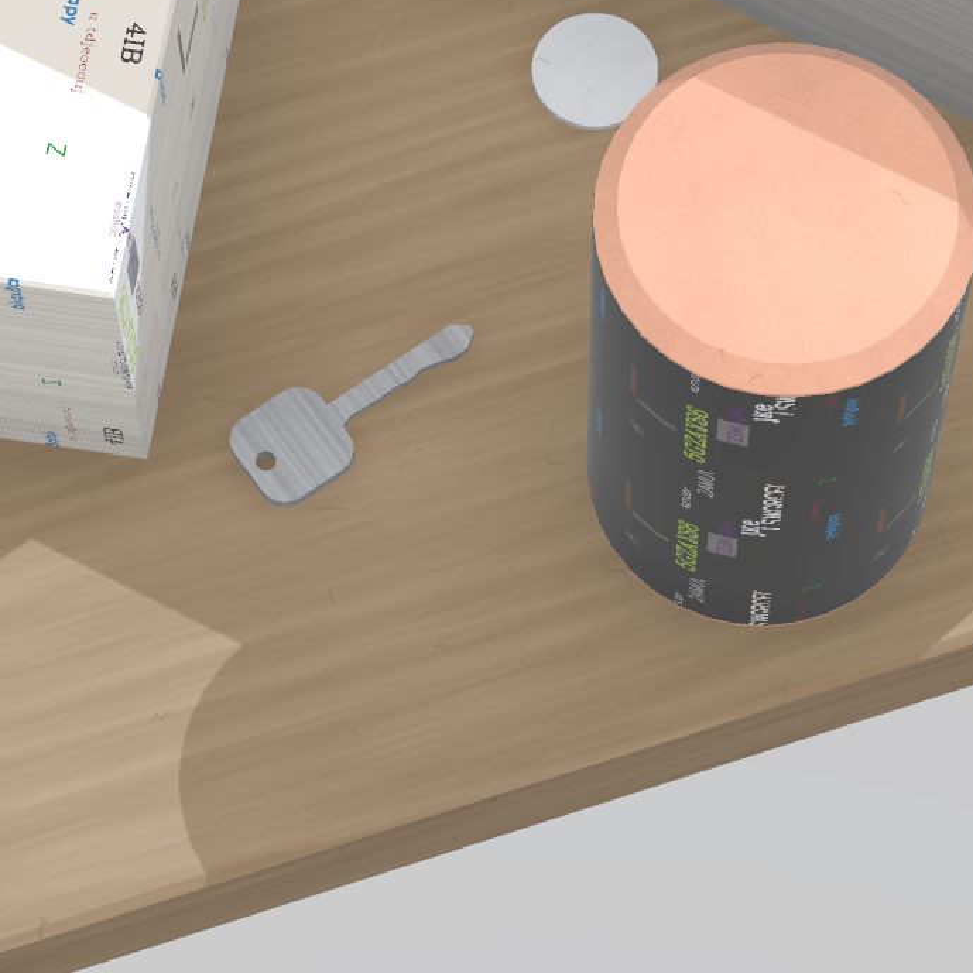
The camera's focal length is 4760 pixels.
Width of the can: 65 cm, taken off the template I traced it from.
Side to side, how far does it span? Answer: I think there's been a mix-up: it looks like 65 millimeters, not 65 cm.
